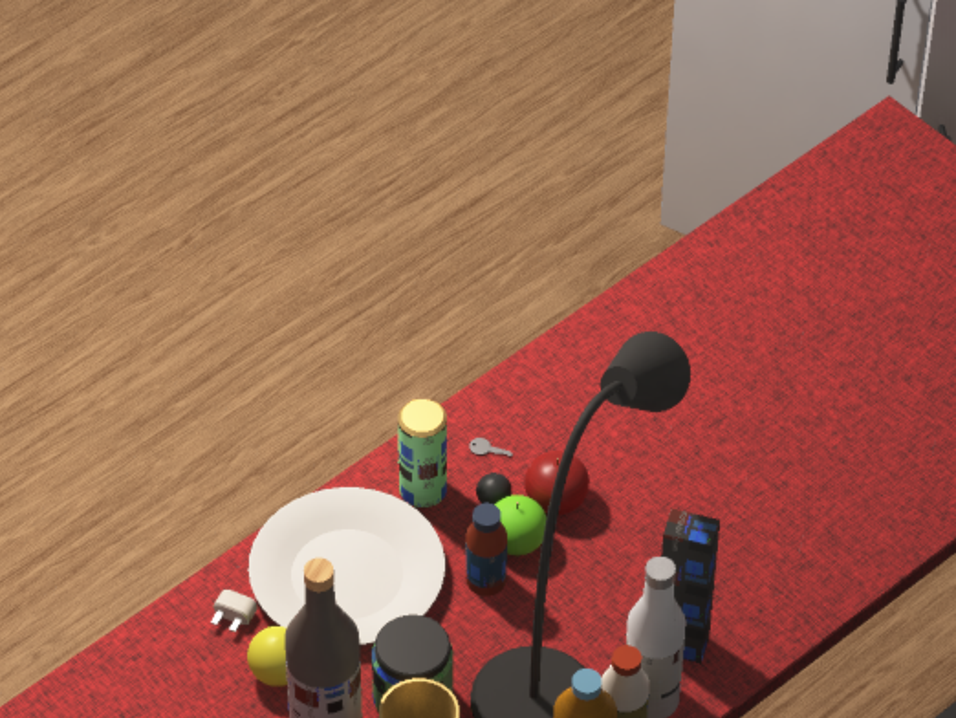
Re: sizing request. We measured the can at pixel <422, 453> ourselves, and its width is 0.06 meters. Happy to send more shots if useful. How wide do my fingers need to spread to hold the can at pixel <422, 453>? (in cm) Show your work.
Actual size = 6.0 cm (your figure)
No estimate is needed, so the answer is 6.0 cm.
